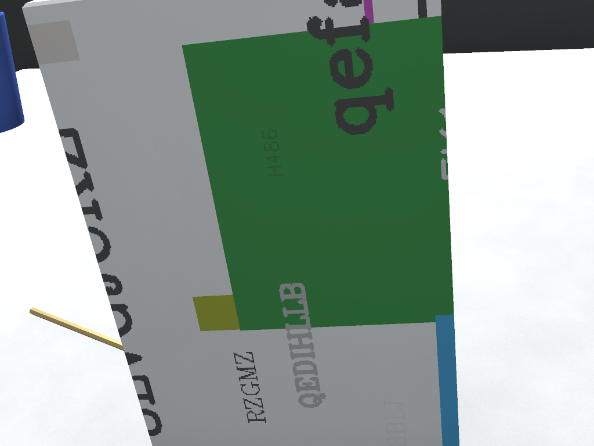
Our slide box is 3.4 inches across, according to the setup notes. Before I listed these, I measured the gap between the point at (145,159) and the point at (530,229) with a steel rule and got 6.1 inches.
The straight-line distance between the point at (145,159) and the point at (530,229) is 6.1 inches.
